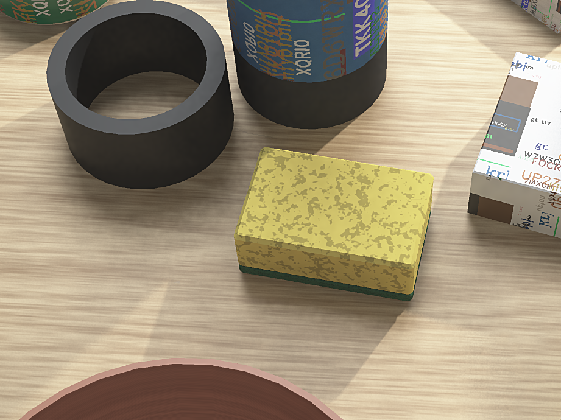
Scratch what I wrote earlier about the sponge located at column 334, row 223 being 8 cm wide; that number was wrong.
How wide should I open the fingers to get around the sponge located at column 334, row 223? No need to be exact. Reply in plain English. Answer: The sponge located at column 334, row 223 measures 7 cm across.
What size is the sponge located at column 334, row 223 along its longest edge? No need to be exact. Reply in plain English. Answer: The overall length of the sponge located at column 334, row 223 works out to 9 cm.
